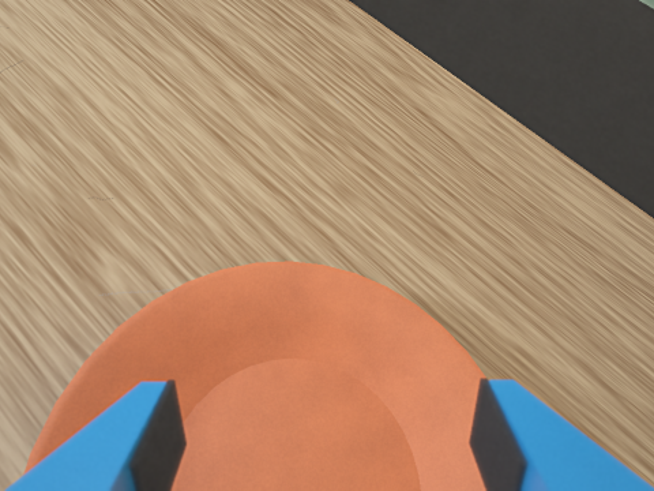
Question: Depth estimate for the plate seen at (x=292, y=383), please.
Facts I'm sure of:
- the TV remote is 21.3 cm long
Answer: Around 19.4 cm.

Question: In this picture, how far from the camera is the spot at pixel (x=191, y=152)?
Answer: It's 26 cm away.

